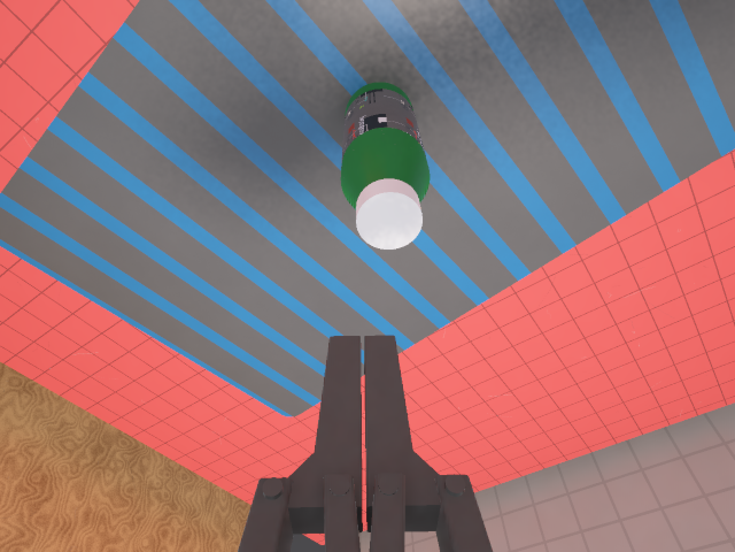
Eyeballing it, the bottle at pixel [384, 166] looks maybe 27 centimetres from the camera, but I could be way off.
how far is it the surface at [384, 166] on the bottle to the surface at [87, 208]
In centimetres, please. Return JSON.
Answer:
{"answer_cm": 25.9}
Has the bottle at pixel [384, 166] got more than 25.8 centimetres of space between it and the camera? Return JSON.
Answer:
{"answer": false}
